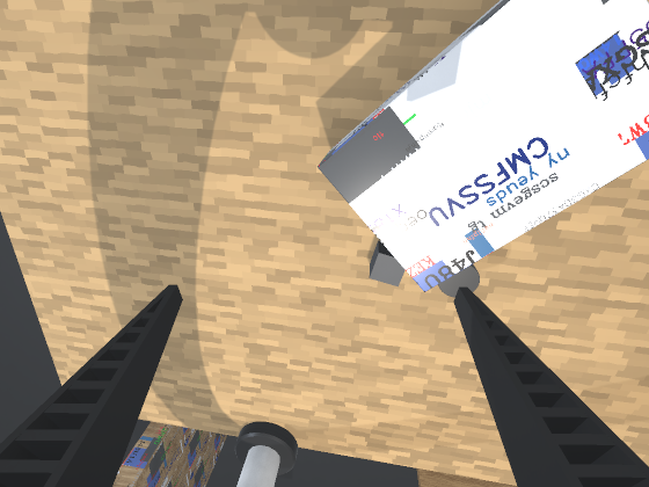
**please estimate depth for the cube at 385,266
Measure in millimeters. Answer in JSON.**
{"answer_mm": 312}

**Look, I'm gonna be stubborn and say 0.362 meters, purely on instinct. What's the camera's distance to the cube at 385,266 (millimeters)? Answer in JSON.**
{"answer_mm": 312}

